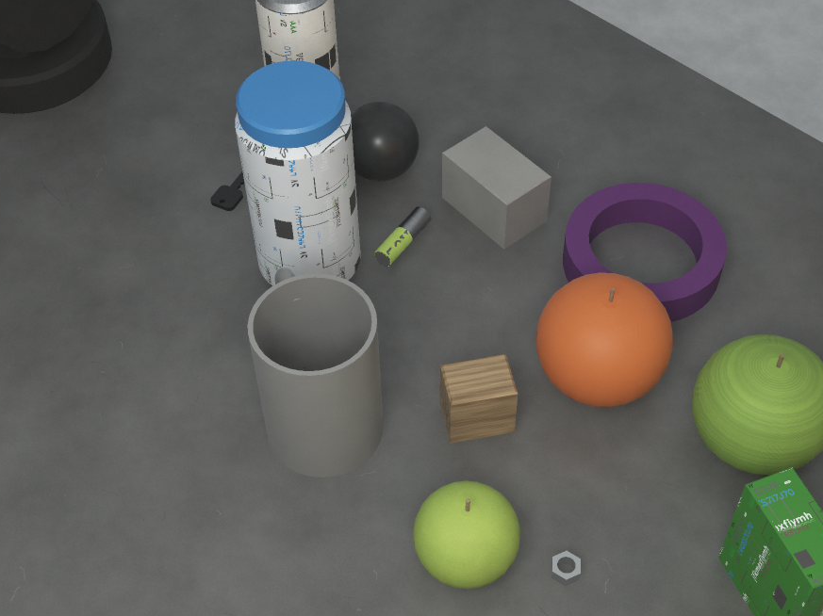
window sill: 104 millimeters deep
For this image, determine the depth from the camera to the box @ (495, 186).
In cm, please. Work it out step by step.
Actual size ≈ 8.3 cm
Opposite edges: (450, 148), (541, 224)
Apparent size = √((541 − 450)² + (224 − 148)²) = 119 px
Focal length ≈ 1270 px
Distance from the camera = focal length × actual size / apparent size = 1270 × 8.3 / 119 = 88.6 cm
